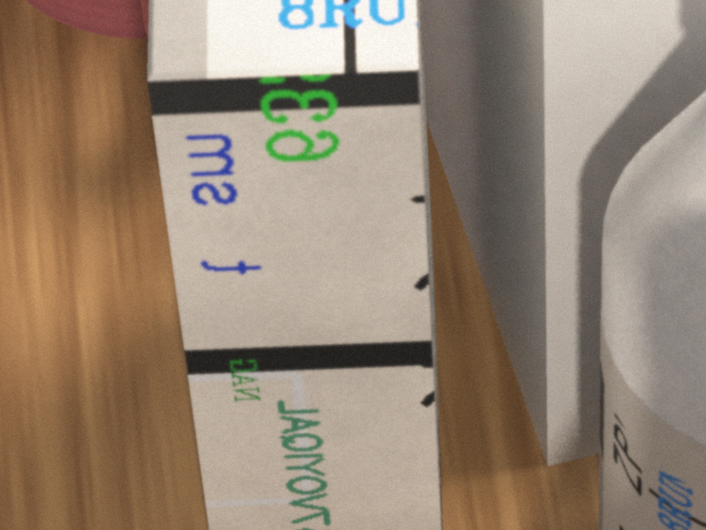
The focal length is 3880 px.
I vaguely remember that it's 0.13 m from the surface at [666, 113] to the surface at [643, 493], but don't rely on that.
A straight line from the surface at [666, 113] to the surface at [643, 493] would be 0.067 m long.
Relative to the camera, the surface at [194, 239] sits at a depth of 0.602 m.
